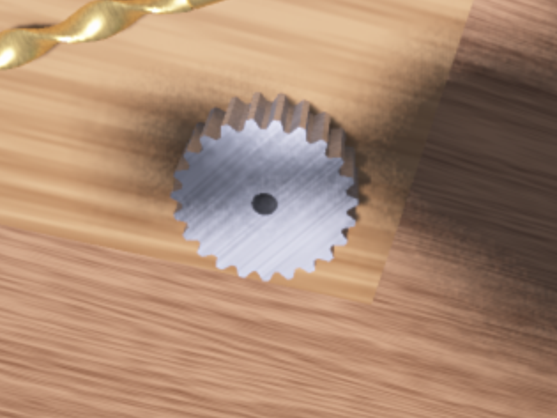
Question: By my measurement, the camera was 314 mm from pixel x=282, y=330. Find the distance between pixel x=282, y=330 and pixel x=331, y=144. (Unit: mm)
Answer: 83

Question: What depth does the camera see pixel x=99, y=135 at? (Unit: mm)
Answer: 279

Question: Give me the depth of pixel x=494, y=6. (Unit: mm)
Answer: 246

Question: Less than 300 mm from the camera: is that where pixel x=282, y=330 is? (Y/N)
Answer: N

